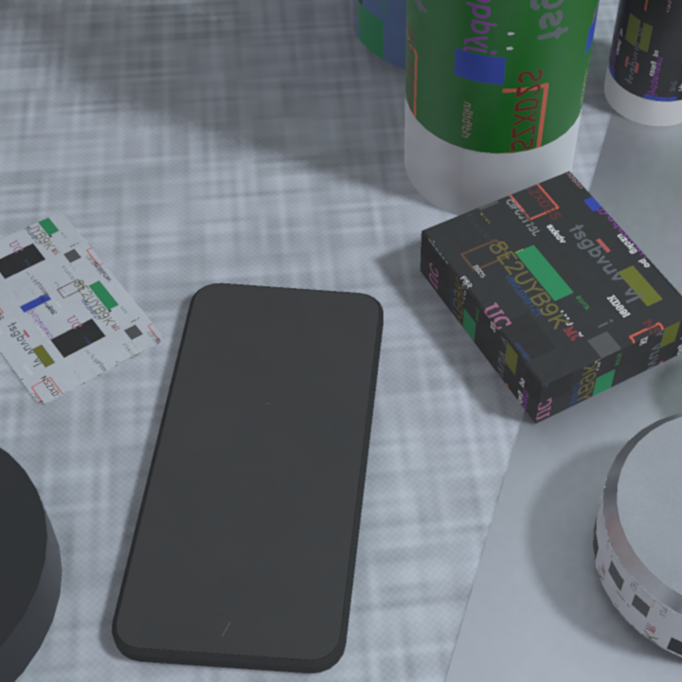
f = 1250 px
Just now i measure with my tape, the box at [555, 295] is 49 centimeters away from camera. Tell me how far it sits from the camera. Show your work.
Depth ≈ 49.0 cm (as stated)
There's nothing to calculate: the depth is 49.0 cm.
